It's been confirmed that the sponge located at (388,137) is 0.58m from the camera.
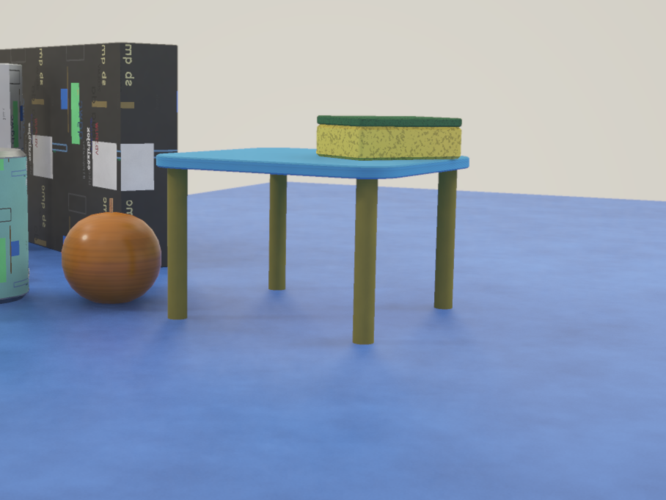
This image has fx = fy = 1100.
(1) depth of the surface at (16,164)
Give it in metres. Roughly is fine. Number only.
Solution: 0.63
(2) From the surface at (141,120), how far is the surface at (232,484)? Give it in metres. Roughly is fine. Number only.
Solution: 0.45
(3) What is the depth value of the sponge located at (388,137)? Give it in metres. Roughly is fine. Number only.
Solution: 0.58
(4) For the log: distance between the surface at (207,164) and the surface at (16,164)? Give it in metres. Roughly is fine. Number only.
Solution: 0.13
